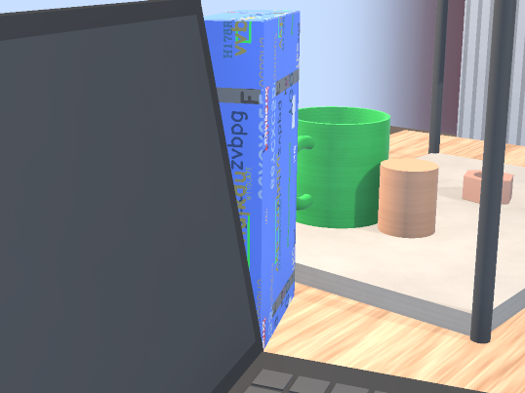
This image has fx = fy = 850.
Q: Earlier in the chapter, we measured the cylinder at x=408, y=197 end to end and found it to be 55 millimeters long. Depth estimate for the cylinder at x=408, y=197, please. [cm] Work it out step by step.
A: Physical span ≈ 5.5 cm, as given
Edge pixels: (405, 237), (410, 159)
Span in pixels = √((410 − 405)² + (237 − 159)²) = 78 px
Depth = focal length × physical span / span in pixels = 850 × 5.5 / 78 = 59.9 cm
